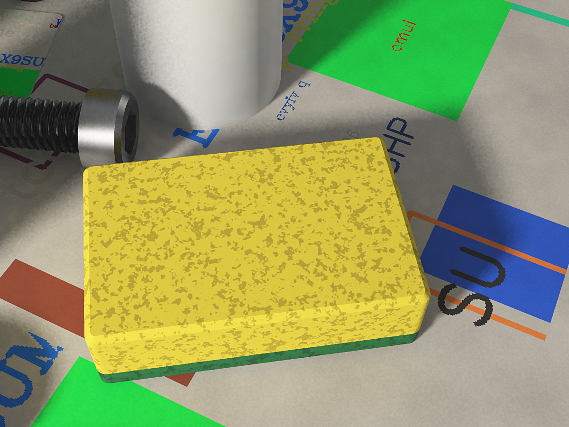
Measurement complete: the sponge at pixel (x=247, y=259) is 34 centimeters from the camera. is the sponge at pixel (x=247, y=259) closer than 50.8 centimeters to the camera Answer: Yep
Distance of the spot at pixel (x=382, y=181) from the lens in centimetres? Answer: Roughly 36.7 centimeters
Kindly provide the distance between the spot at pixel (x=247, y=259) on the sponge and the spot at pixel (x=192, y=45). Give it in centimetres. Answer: Roughly 11.7 centimeters
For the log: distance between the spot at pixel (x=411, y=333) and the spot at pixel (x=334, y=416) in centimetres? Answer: Roughly 5.1 centimeters
